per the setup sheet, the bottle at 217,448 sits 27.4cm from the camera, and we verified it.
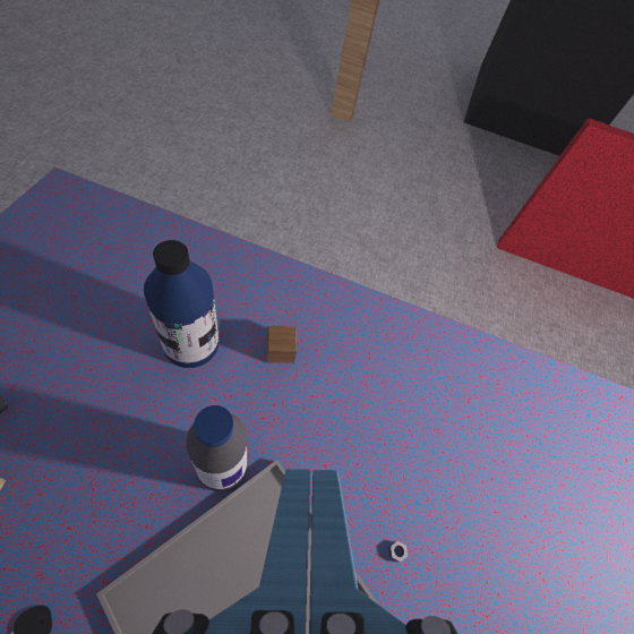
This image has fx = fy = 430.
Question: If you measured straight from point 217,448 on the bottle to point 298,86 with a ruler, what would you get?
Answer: 159cm

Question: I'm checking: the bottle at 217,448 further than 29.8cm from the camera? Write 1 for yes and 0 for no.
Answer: 0

